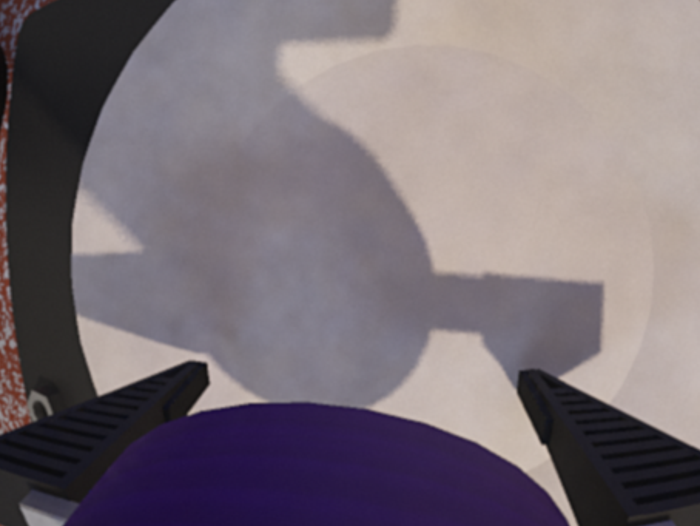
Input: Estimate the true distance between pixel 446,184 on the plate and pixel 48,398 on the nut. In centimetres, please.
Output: Around 19.9 centimetres.
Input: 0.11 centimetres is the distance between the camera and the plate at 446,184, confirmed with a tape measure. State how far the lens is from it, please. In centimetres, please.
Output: About 14.7 centimetres, going by the photo. Is 0.11 centimetres a typo?
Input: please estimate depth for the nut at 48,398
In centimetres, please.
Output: Around 18.9 centimetres.
